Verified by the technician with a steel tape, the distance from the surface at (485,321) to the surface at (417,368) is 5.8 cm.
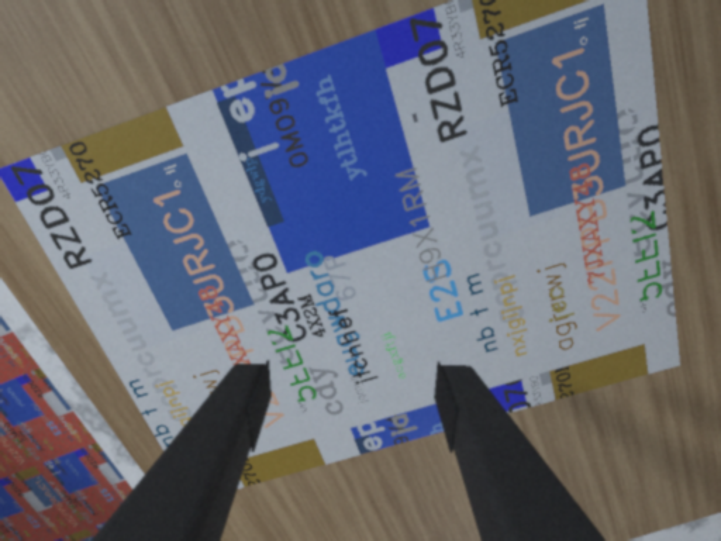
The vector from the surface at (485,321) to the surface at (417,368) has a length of 5.8 cm.
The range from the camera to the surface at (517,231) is 25.3 cm.
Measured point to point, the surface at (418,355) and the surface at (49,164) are 26.3 cm apart.
